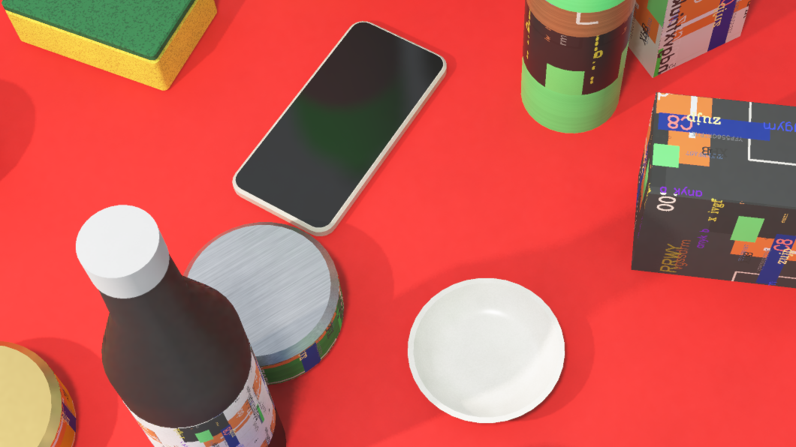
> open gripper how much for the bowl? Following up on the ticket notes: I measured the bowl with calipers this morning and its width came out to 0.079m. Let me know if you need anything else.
0.079m
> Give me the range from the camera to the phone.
That's 0.714m.
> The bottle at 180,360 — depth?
Depth: 0.487m.
